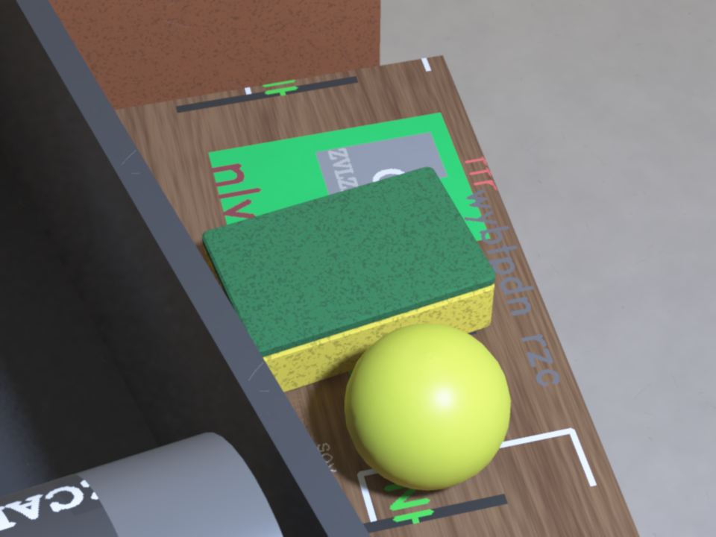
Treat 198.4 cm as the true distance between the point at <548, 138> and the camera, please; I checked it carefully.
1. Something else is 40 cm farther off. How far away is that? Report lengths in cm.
238.4 cm
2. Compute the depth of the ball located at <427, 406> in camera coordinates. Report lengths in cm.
63.8 cm
